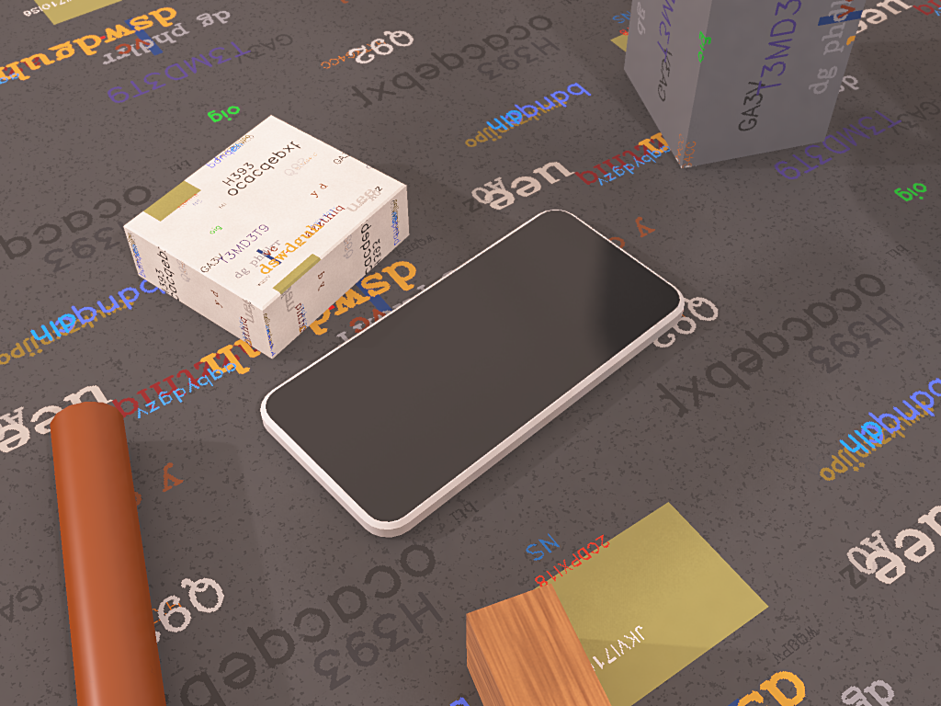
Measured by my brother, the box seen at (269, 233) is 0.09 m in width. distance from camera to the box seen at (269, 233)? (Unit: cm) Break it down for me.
Physical size = 9.0 cm (your figure)
Endpoints: (185, 304), (348, 156)
Size in pixels = sqrt((348 - 185)^2 + (304 - 156)^2) = 220 px
Focal length ≈ 1180 px
Distance from the camera = focal length * physical size / size in pixels = 1180 * 9.0 / 220 = 48.3 cm
